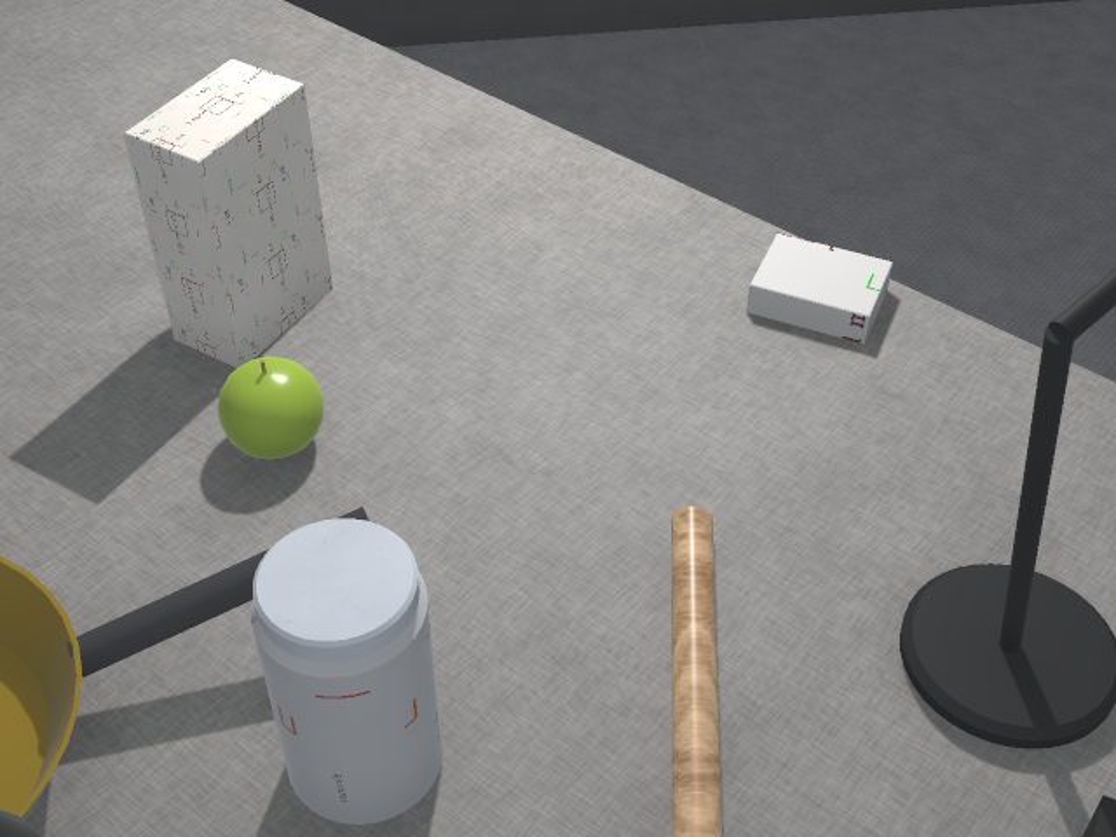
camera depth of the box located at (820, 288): 101 cm
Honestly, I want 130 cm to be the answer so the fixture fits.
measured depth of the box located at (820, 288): 101 cm
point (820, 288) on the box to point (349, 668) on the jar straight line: 49.7 cm
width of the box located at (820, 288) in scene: 8.7 cm
